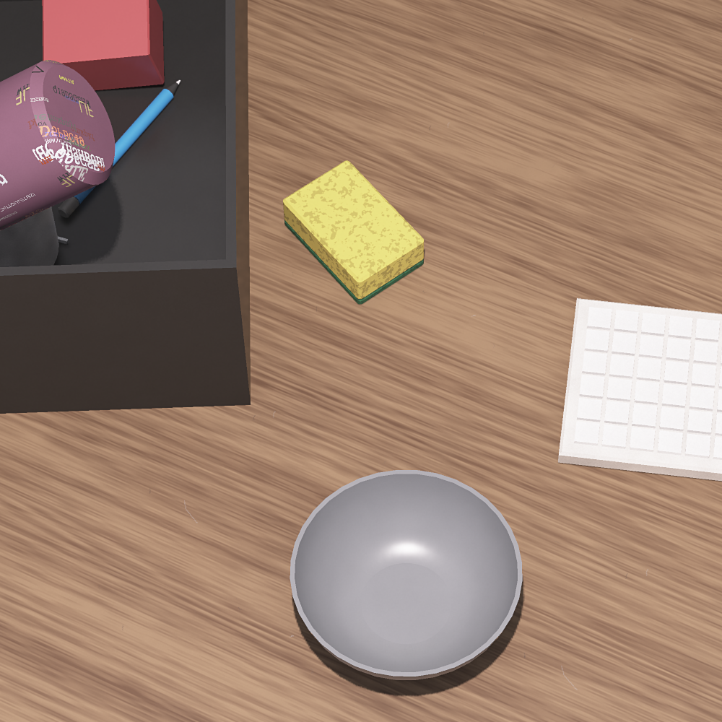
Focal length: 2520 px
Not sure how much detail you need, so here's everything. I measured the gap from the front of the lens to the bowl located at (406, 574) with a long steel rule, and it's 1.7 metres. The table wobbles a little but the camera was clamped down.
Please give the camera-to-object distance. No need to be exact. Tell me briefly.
The answer is 1.7 metres.
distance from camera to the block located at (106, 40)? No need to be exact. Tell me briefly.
The depth is 1.9 metres.
